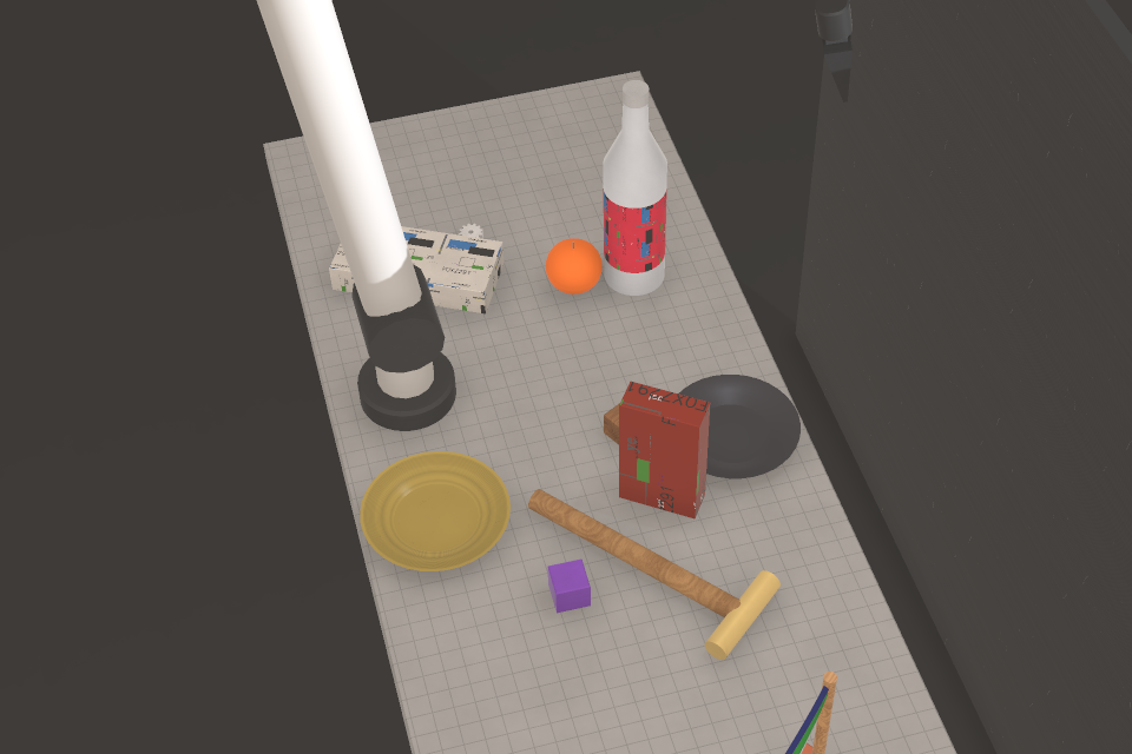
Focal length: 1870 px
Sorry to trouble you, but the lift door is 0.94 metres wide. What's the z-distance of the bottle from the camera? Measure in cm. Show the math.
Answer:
Real span ≈ 7.2 cm
Endpoints: (604, 187), (665, 187)
Span in the image = 665 - 604 = 61 px
Distance from the camera = focal length × real span / span in the image = 1870 × 7.2 / 61 = 220.7 cm
